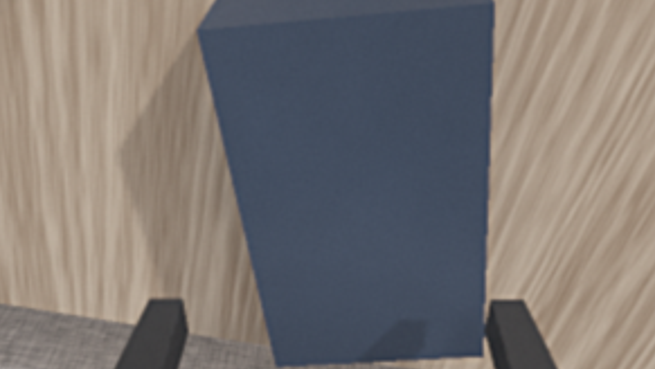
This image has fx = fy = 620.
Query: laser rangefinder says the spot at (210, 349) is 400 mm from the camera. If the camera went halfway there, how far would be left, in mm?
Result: 200 mm
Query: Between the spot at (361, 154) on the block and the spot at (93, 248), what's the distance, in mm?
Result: 88 mm
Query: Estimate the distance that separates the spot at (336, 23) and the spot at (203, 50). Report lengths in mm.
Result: 21 mm
